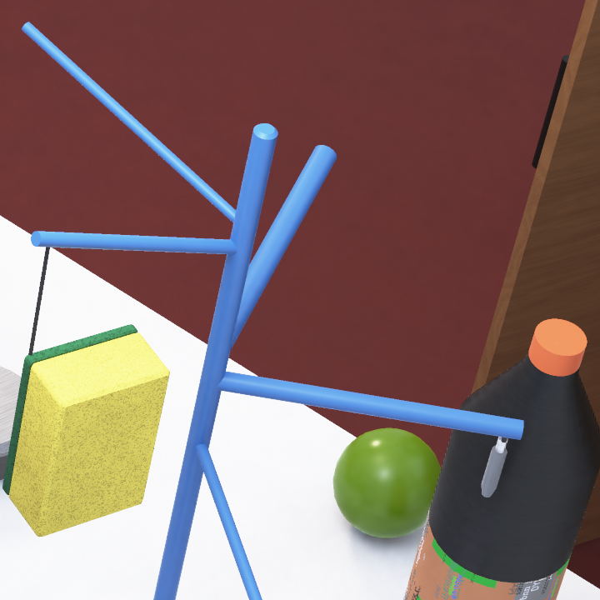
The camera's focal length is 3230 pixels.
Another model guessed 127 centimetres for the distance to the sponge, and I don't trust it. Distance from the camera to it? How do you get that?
Real size ≈ 7.4 cm
Opposite edges: (14, 418), (154, 442)
Apparent size = √((154 − 14)² + (442 − 418)²) = 142 px
Distance from the camera = focal length × real size ÷ apparent size = 3230 × 7.4 ÷ 142 = 168.3 cm
